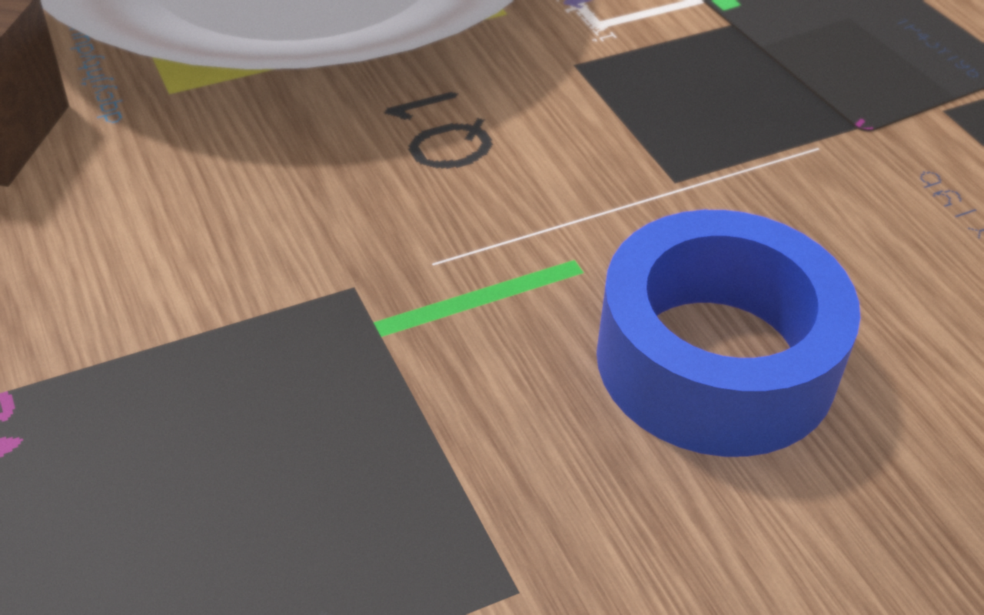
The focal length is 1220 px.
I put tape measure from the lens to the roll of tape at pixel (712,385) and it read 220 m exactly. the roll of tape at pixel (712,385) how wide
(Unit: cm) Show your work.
220 m can't be right, so I'll go by the picture.
Distance ≈ 22.3 cm
Edges: (601, 316), (851, 350)
Apparent size = √((851 − 601)² + (350 − 316)²) = 252 px
Real size = distance × apparent size ÷ focal length = 22.3 × 252 ÷ 1220 = 4.6 cm
